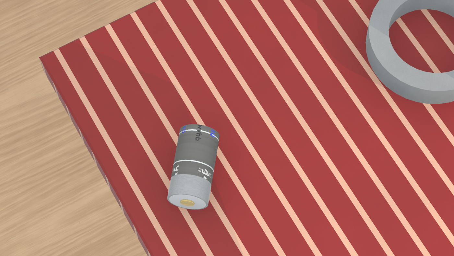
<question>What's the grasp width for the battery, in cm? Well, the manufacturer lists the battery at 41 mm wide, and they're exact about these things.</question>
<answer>4.1 centimeters</answer>
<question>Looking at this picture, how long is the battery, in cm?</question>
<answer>8.6 centimeters</answer>
